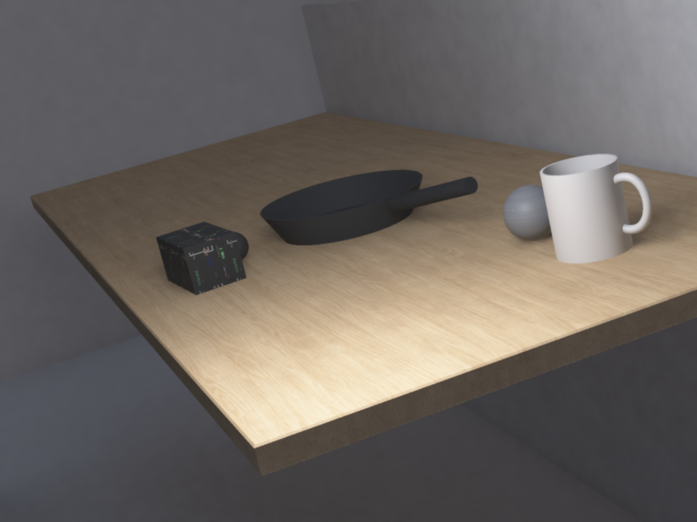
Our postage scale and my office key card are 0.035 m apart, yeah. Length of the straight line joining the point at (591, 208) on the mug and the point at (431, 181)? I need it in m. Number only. 0.63
